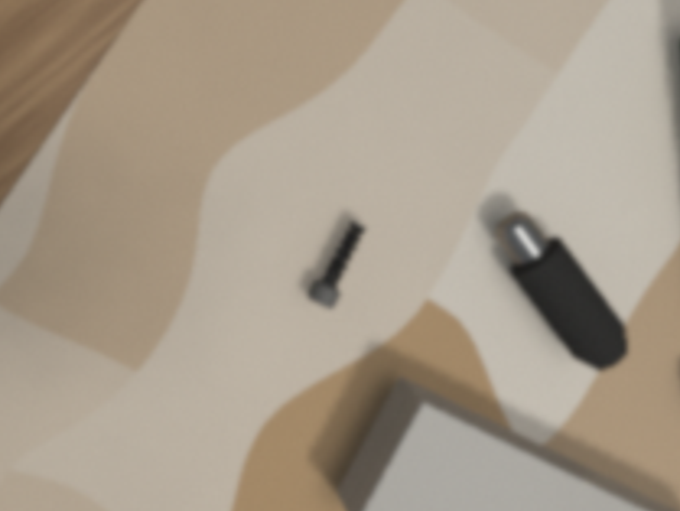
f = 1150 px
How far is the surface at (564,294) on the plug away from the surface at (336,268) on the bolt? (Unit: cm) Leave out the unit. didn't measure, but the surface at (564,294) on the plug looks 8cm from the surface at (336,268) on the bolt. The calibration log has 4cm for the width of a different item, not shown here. 7
